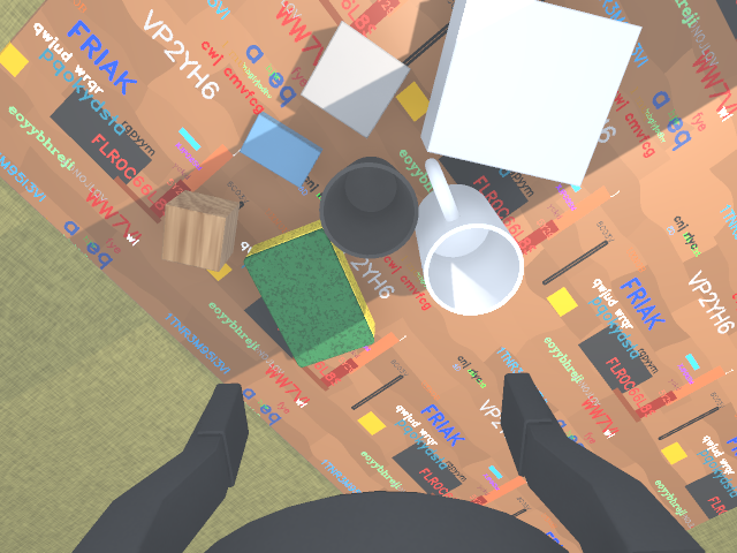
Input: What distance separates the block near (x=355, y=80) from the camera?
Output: 35.4 cm.
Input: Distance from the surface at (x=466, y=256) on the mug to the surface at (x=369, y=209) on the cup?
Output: 9.4 cm.
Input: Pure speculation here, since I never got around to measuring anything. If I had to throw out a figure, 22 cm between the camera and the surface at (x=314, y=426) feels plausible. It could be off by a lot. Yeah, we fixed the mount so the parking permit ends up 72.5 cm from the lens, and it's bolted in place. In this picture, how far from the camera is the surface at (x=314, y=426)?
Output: 53.9 cm.
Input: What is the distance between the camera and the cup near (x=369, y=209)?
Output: 44.1 cm.
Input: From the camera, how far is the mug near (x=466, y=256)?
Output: 45.2 cm.
